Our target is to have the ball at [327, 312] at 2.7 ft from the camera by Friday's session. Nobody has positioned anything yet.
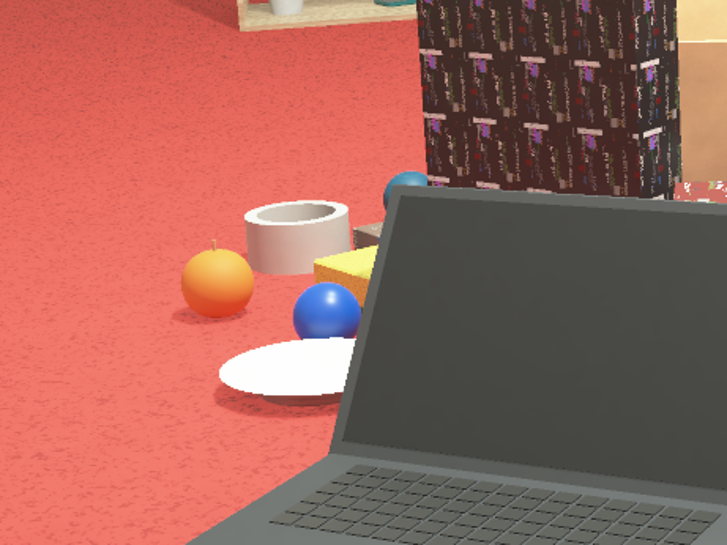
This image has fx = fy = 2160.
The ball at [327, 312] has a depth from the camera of 5.7 ft.
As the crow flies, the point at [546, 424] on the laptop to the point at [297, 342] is 1.2 ft.
